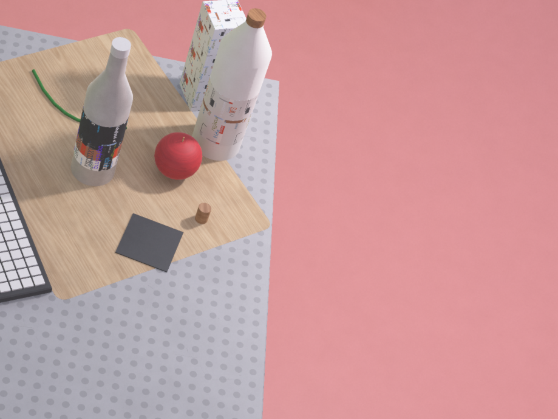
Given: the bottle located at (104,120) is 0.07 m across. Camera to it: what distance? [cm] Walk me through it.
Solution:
Real size = 7.0 cm (given)
Endpoints: (83, 105), (128, 117)
Size in the image = sqrt((128 - 83)^2 + (117 - 105)^2) = 47 px
Focal length ≈ 1430 px
Distance = focal length * real size / size in the image = 1430 * 7.0 / 47 = 213.0 cm
